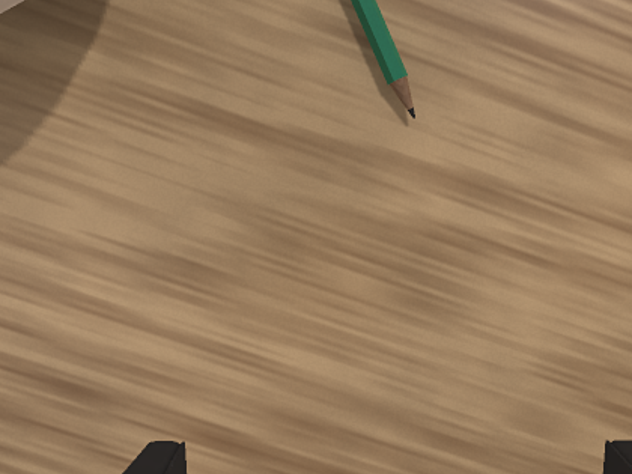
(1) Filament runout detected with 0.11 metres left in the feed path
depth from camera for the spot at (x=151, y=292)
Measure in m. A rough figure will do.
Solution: 0.21 metres
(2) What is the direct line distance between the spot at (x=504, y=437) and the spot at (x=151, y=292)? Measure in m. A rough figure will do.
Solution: 0.14 metres
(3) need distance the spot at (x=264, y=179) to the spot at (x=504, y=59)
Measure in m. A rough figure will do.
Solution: 0.09 metres
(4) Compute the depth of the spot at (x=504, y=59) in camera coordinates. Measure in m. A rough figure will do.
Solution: 0.2 metres
